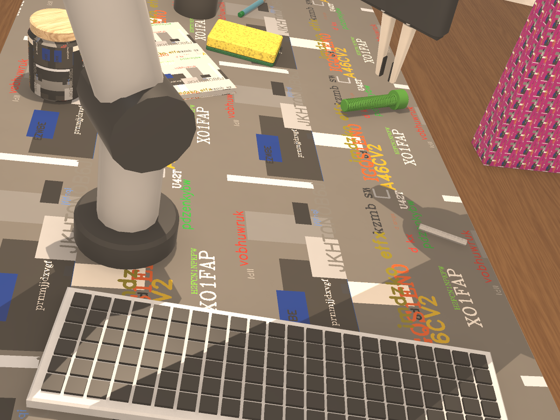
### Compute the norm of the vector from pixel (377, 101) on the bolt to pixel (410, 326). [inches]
Roughly 17 inches.

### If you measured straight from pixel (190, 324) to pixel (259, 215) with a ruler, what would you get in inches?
Approximately 8 inches.

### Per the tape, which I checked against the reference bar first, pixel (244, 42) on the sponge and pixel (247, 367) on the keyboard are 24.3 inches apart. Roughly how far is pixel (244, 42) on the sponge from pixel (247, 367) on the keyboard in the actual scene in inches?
24.3 inches, as you mentioned.

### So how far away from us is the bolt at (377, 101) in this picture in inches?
The camera is 40.6 inches from the bolt at (377, 101).

